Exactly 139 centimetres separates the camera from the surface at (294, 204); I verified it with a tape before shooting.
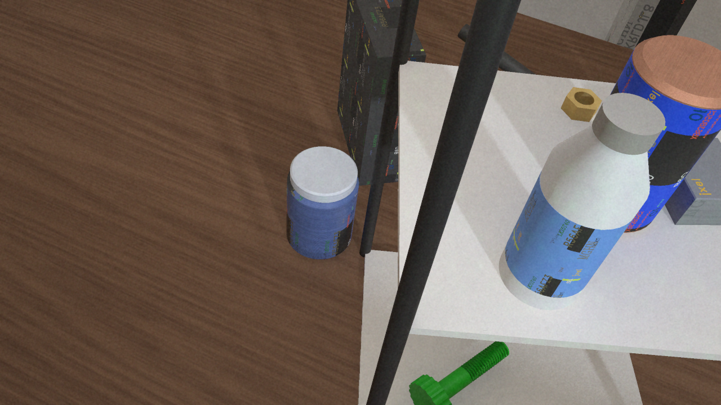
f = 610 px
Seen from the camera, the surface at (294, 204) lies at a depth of 139 centimetres.
